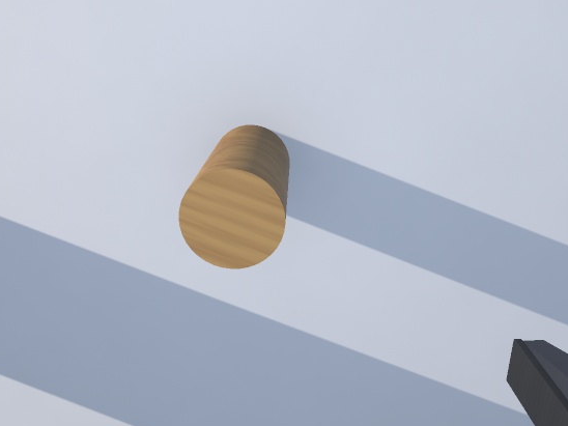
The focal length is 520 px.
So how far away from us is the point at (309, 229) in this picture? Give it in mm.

237 mm

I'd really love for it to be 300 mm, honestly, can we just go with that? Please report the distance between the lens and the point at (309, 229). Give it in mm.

237 mm

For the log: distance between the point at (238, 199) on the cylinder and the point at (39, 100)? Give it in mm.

116 mm

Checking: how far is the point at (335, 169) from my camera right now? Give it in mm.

227 mm

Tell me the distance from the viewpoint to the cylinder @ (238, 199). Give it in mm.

159 mm

